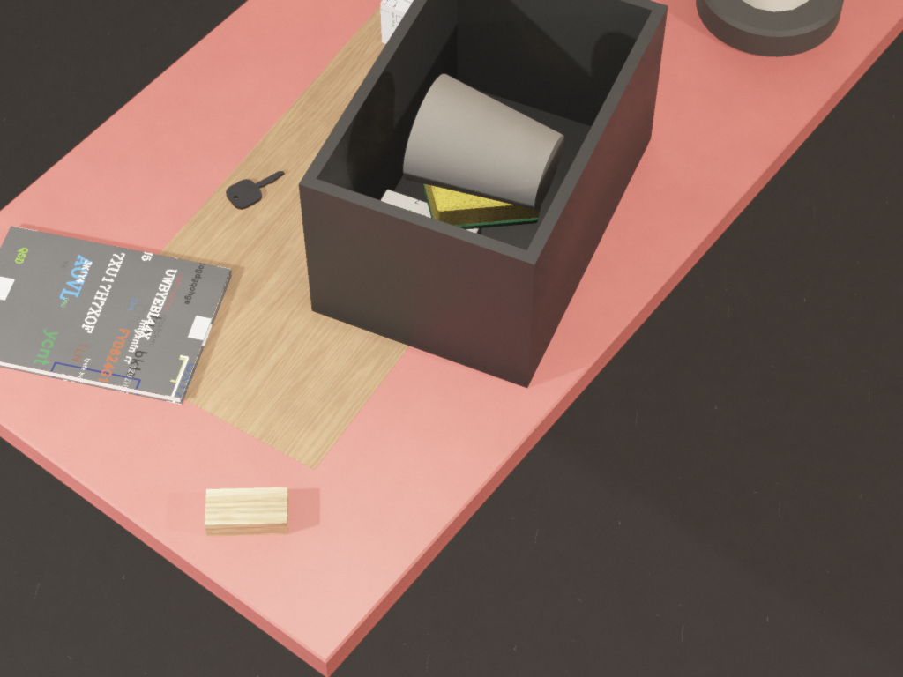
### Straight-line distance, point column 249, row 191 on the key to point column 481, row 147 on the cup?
Approximately 0.29 m

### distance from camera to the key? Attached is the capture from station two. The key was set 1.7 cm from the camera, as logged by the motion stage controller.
That 1.7 cm doesn't fit this picture. I'd estimate 1.7 m.

